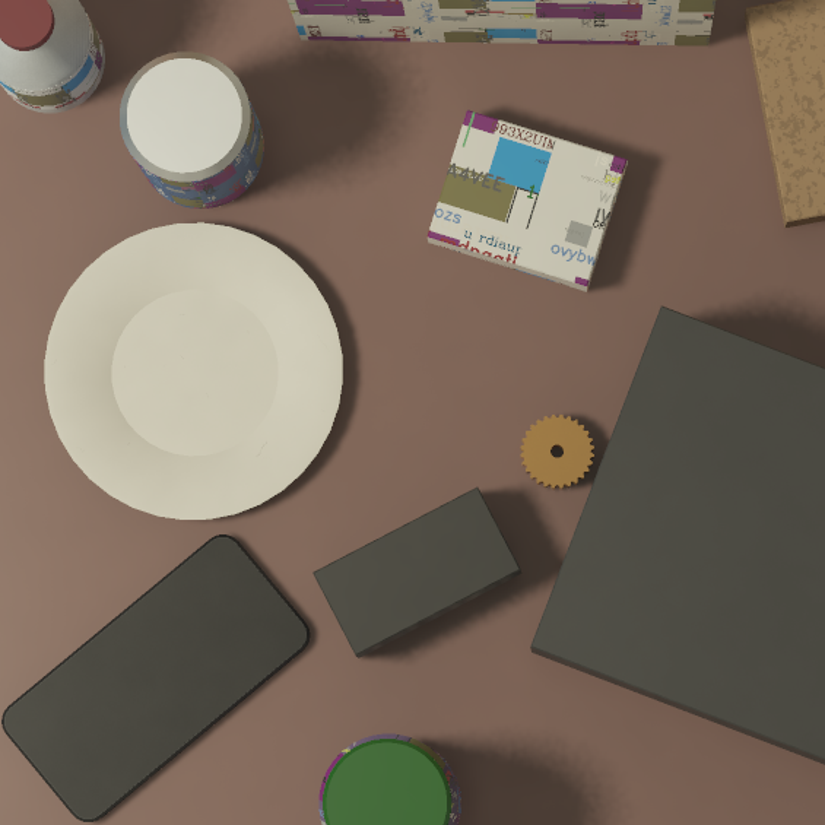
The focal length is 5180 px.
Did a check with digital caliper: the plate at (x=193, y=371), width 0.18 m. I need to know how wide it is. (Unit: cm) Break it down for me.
Real span = 18.0 cm (from the question)
No estimate is needed, so the answer is 18.0 cm.
